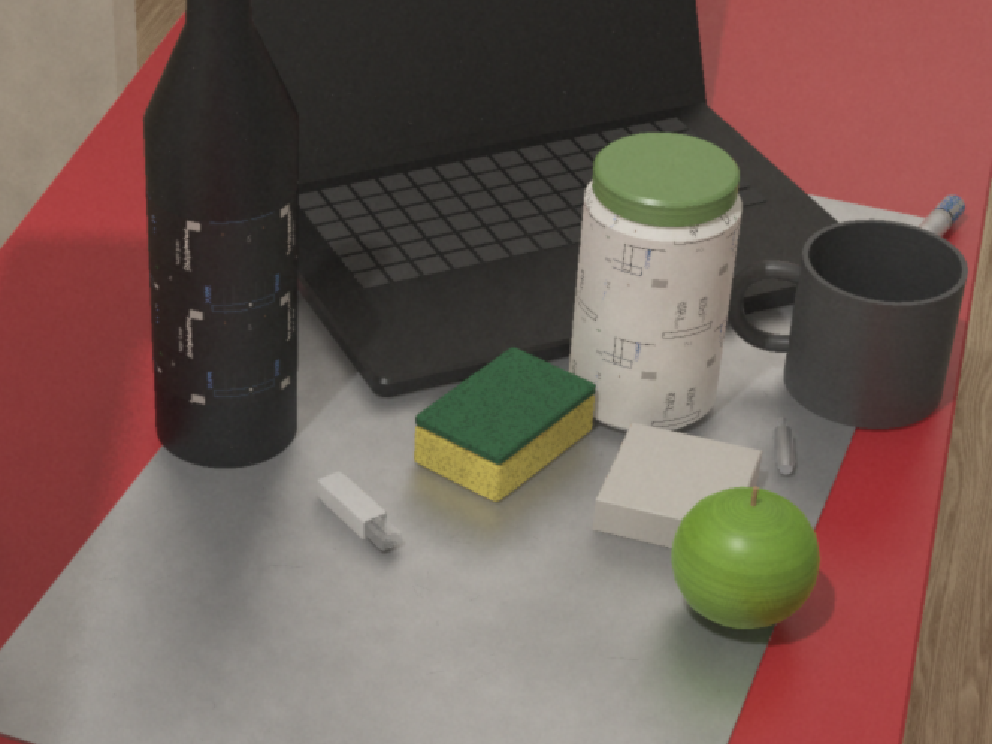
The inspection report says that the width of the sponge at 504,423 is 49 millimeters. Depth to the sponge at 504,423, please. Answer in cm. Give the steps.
Physical span ≈ 4.9 cm (from the question)
Opposite edges: (469, 378), (539, 468)
Apparent span = √((539 − 469)² + (468 − 378)²) = 114 px
Focal length ≈ 2340 px
Distance from the camera = focal length × physical span ÷ apparent span = 2340 × 4.9 ÷ 114 = 100.6 cm
